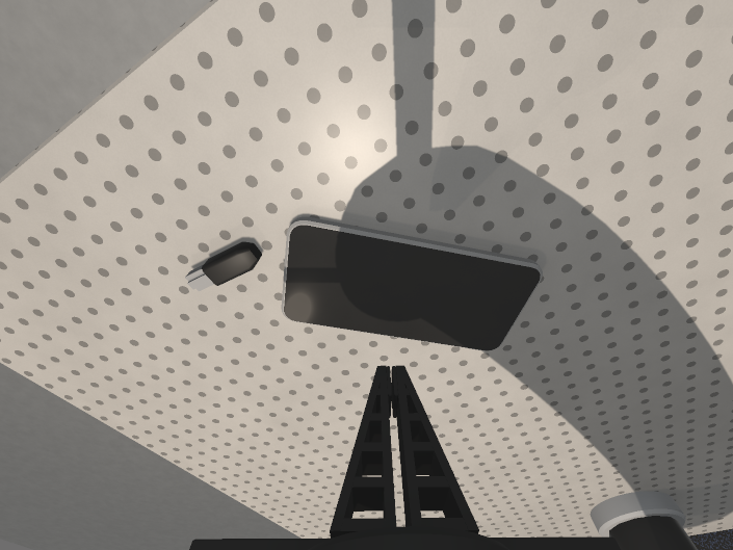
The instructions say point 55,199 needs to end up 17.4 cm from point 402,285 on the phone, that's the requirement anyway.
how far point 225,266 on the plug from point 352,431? 19.8 cm
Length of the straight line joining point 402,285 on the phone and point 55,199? 19.6 cm
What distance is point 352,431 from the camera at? 29 cm
